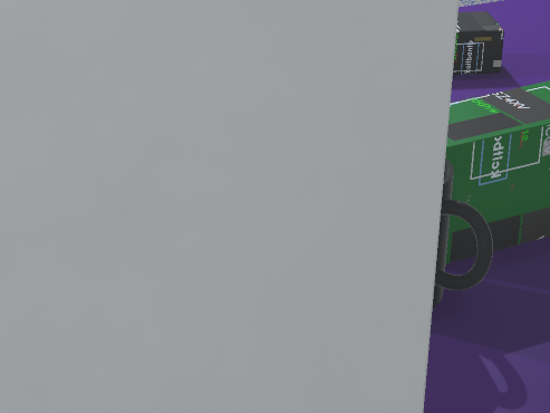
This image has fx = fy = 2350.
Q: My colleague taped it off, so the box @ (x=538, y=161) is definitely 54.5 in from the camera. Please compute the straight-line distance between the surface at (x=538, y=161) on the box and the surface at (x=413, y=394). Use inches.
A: 15.3 in
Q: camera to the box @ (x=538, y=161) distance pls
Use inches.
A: 54.5 in
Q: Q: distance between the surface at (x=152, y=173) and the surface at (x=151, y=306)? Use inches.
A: 2.3 in
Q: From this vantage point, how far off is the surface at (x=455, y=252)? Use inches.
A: 54.1 in
